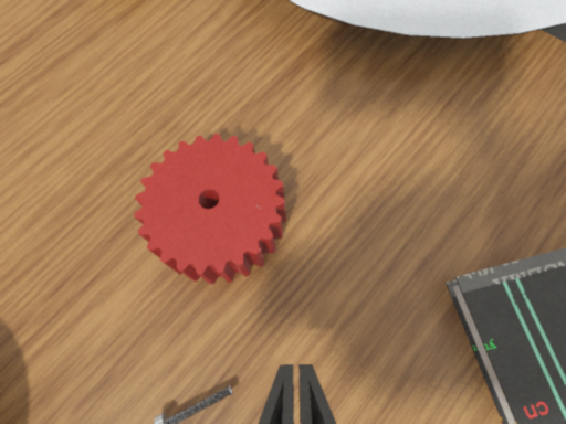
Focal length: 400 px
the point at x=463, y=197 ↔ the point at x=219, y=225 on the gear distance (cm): 9.2
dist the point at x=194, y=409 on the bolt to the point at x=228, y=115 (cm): 11.1
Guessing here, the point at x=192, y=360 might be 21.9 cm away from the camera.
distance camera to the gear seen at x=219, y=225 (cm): 13.1
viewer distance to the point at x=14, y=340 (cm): 13.9
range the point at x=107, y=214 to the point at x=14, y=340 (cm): 5.3
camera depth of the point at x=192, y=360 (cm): 13.4
